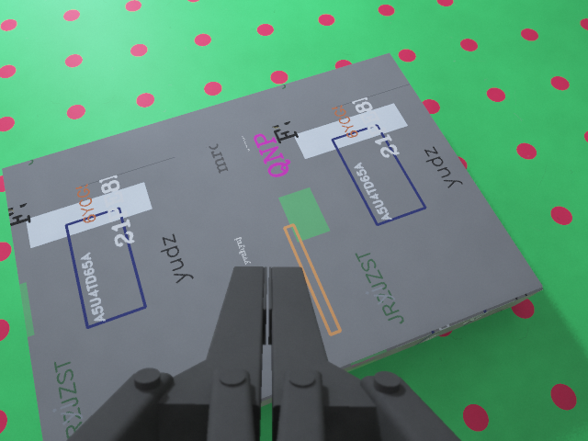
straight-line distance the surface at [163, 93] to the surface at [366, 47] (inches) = 6
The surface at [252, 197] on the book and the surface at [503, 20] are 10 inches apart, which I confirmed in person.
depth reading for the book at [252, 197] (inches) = 10
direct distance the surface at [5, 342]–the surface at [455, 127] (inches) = 12
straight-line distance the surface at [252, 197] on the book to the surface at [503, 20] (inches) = 10
